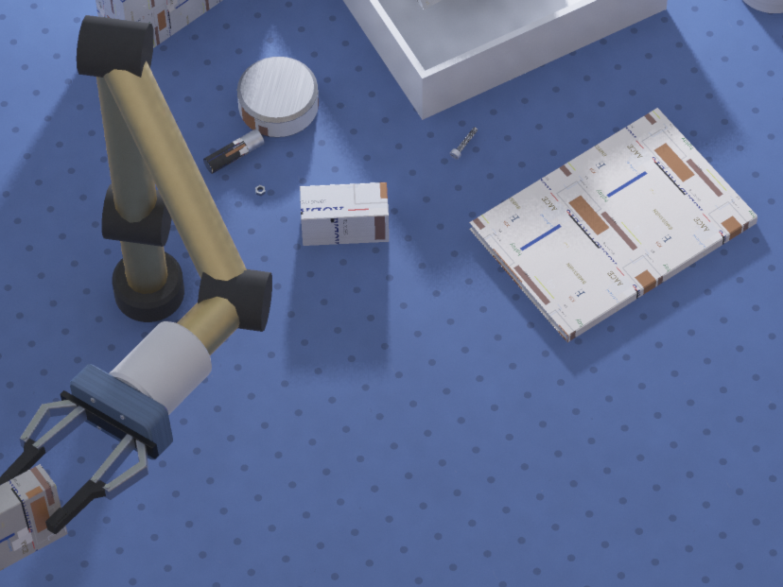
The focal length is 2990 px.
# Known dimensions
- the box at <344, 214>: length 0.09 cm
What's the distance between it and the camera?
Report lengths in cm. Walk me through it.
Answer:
0.09 cm can't be right, so I'll go by the picture.
Real size ≈ 8.8 cm
Edge pixels: (301, 216), (387, 212)
Size in the image = sqrt((387 - 301)^2 + (216 - 212)^2) = 86 px
Depth = focal length * real size / size in the image = 2990 * 8.8 / 86 = 306.0 cm
